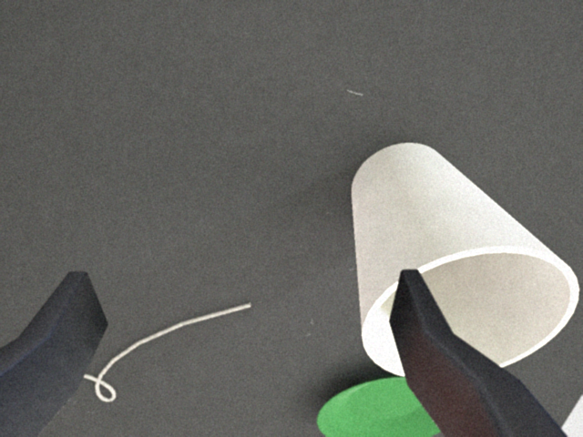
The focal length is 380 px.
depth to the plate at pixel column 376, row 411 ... 435 millimeters
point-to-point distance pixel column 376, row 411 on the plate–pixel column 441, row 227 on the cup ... 355 millimeters
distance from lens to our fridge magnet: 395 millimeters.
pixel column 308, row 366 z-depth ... 380 millimeters
